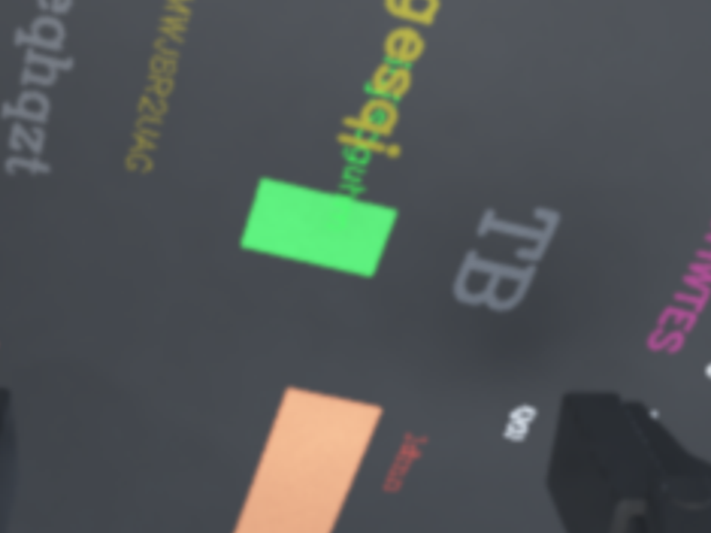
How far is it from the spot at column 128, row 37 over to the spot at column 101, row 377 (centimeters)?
4.6
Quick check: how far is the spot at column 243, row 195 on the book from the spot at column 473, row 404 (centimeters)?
4.5
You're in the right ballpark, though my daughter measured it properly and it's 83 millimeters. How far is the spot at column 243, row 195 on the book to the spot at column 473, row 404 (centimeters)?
8.3
